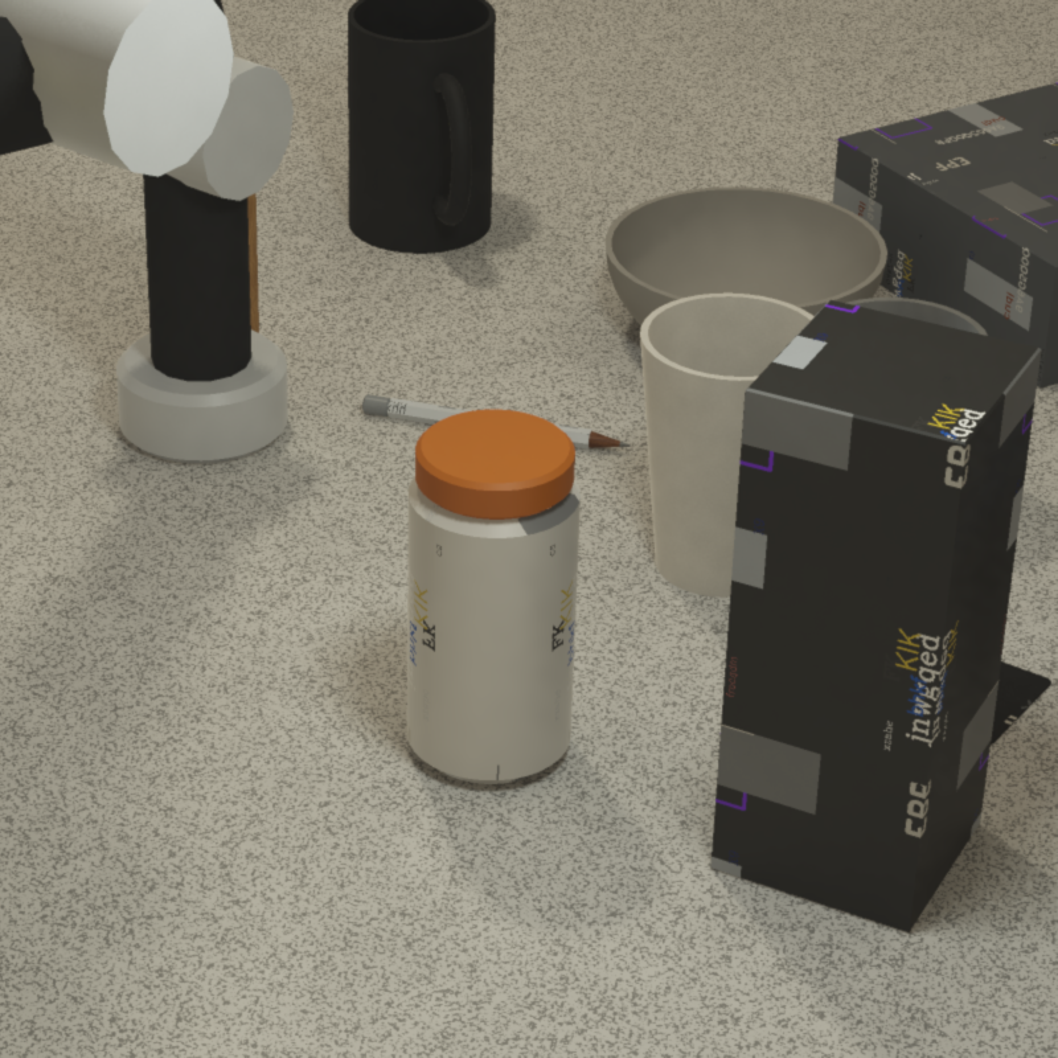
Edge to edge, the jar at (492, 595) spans 6 cm.
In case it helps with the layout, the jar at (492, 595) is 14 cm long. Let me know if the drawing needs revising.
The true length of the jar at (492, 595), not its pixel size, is 14 cm.
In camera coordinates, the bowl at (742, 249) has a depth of 147 cm.
